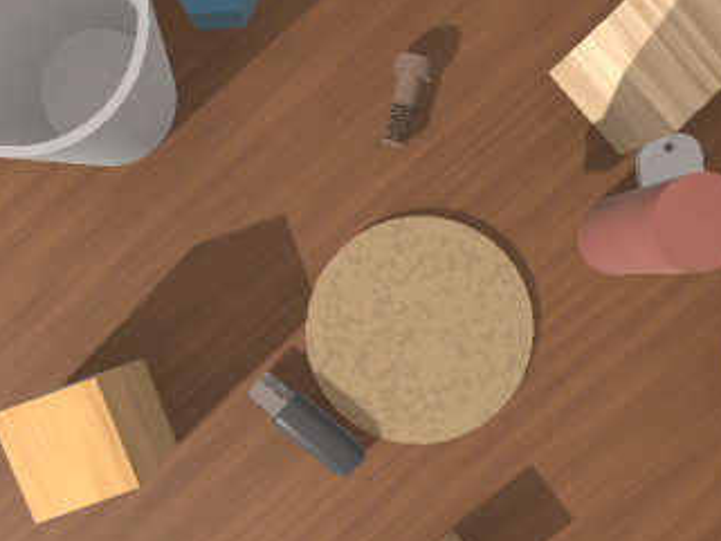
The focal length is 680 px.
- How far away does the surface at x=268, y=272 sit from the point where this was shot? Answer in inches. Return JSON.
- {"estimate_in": 11.1}
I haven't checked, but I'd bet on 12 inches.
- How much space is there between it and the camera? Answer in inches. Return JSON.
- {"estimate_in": 11.1}
